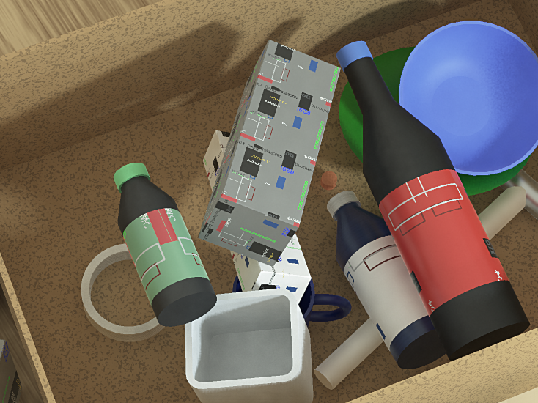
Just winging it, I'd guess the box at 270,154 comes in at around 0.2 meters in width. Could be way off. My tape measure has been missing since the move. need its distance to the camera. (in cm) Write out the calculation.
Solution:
Physical size ≈ 8.0 cm
Endpoints: (229, 140), (313, 166)
Size in pixels = sqrt((313 - 229)^2 + (166 - 140)^2) = 88 px
Focal length ≈ 1580 px
Distance = focal length * physical size / size in pixels = 1580 * 8.0 / 88 = 143.6 cm
